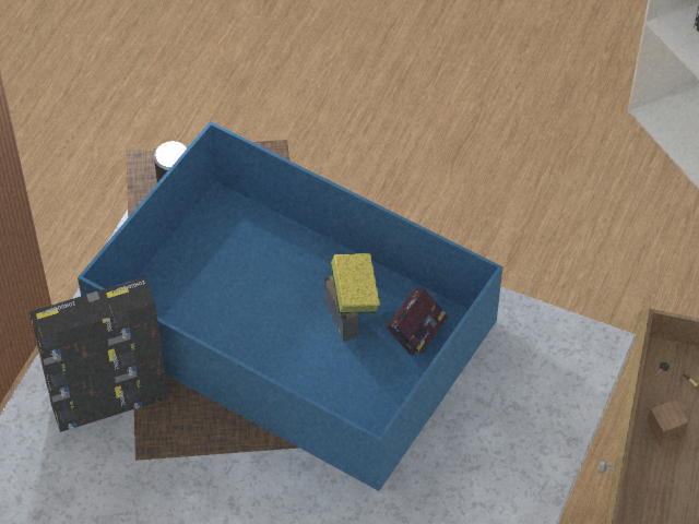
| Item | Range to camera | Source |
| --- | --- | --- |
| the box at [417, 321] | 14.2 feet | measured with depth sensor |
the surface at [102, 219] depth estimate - 18.8 feet
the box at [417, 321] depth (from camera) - 14.2 feet
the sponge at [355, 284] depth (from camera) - 14.1 feet
